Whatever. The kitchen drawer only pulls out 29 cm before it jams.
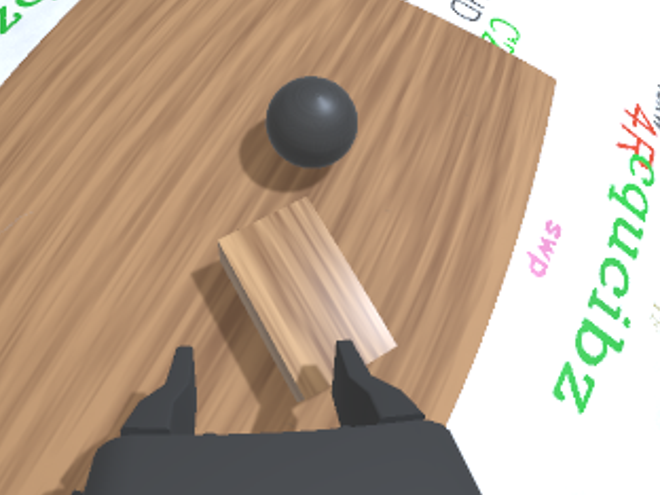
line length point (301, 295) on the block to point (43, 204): 13 cm
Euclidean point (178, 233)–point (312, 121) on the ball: 8 cm
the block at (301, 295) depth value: 20 cm
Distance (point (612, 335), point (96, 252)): 27 cm
